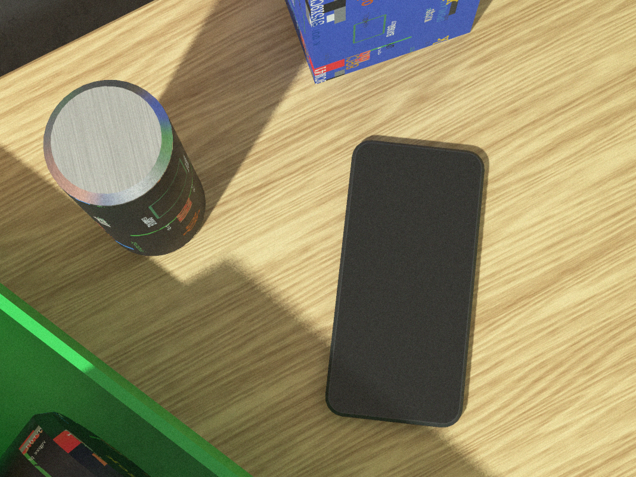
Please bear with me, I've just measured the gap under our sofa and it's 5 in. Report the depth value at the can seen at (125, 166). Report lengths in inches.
19.6 in
